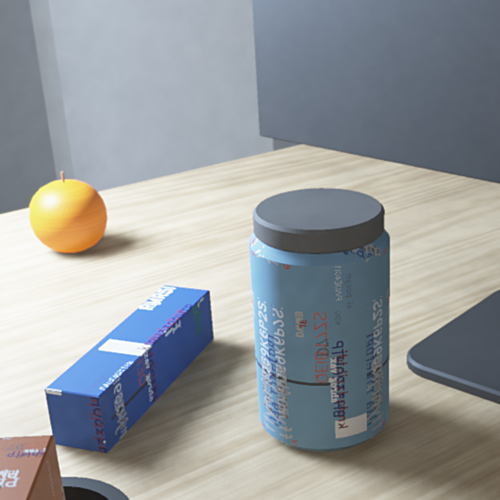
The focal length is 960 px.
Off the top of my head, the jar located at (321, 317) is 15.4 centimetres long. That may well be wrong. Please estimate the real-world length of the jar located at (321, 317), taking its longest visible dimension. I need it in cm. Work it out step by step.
Distance ≈ 60.4 cm
Opposite edges: (319, 188), (319, 451)
Size in pixels = 451 - 188 = 263 px
Real size = distance · size in pixels / focal length = 60.4 · 263 / 960 = 16.5 cm
